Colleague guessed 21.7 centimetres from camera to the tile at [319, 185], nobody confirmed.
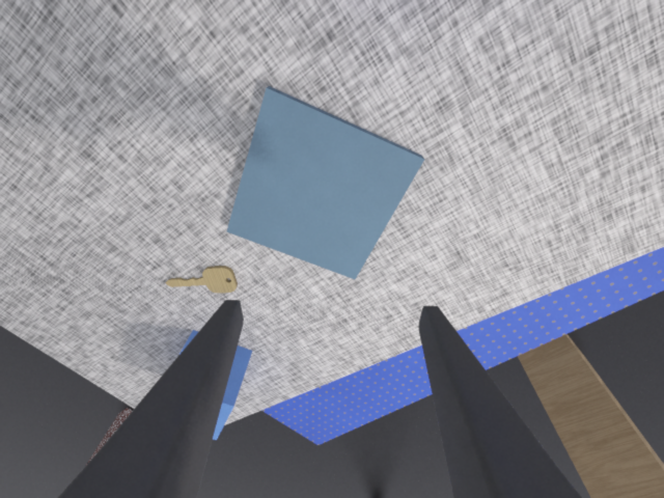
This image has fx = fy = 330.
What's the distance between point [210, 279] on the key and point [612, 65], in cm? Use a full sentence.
The distance from point [210, 279] on the key to point [612, 65] is 24.6 cm.

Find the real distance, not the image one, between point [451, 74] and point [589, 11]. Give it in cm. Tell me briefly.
The Euclidean distance from point [451, 74] to point [589, 11] measures 5.8 cm.

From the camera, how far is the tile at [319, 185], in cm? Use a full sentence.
The z-distance from the camera to the tile at [319, 185] is 17.9 cm.

